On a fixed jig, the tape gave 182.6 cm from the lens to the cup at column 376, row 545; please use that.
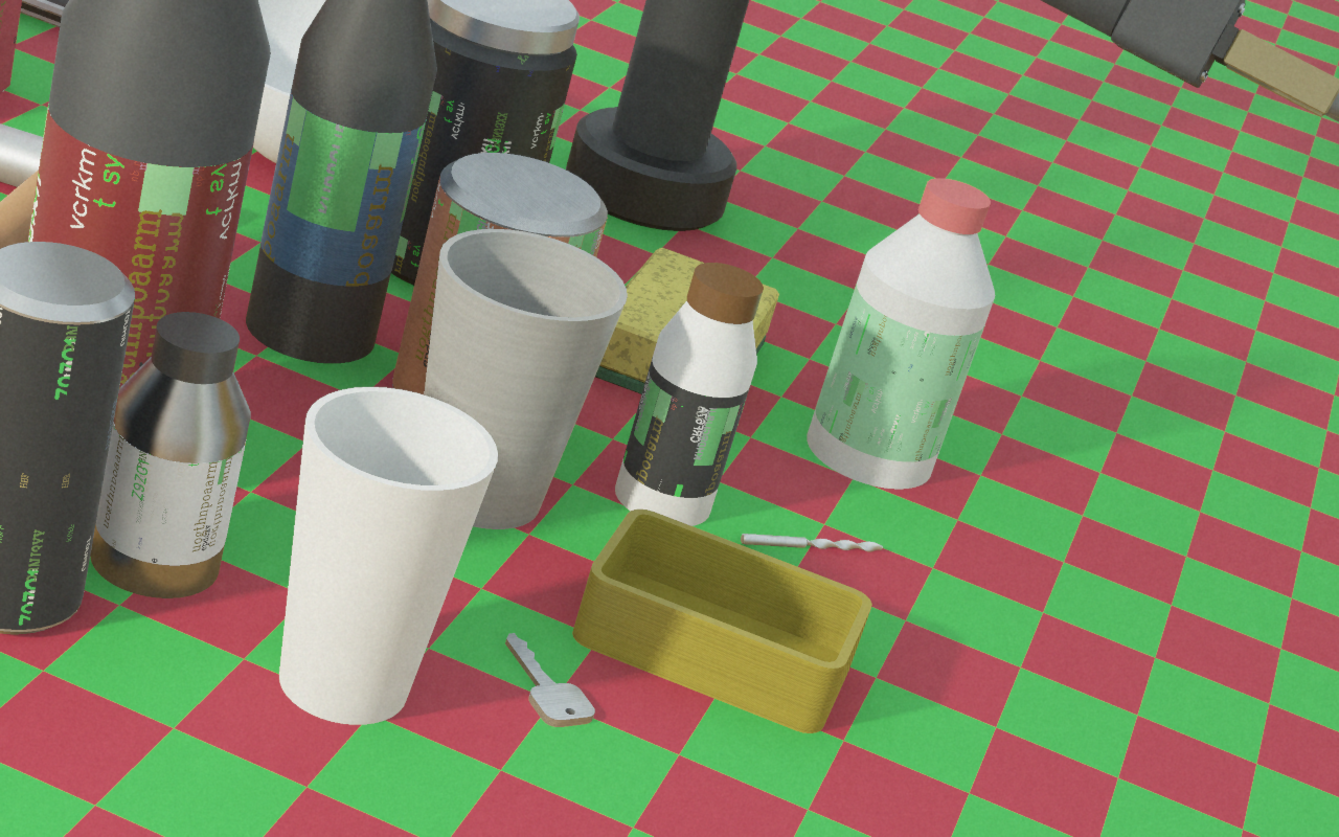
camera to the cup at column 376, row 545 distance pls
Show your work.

Depth = 182.6 cm (from the question)
There's nothing to calculate: the depth is 182.6 cm.
